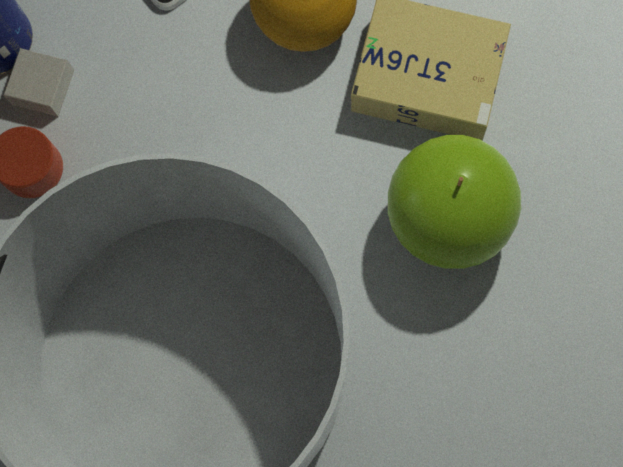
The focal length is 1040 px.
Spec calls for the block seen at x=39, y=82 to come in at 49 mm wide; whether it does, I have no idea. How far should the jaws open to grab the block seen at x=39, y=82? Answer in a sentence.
It's about 36 mm across.
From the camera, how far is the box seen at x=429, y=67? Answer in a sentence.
Its depth is about 664 mm.
